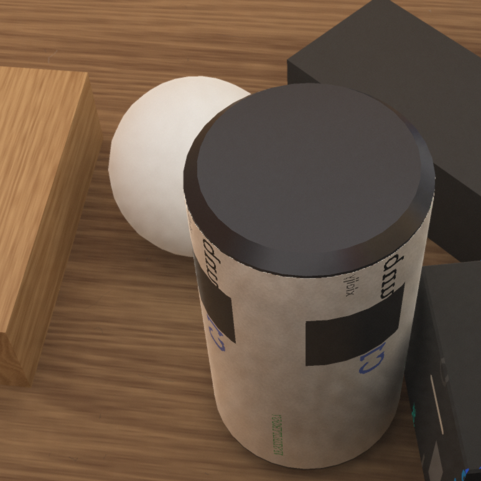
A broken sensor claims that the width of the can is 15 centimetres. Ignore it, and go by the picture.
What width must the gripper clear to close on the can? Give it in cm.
Approximately 6.4 centimetres.

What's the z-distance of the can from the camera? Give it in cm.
It's roughly 24.6 centimetres from the lens.

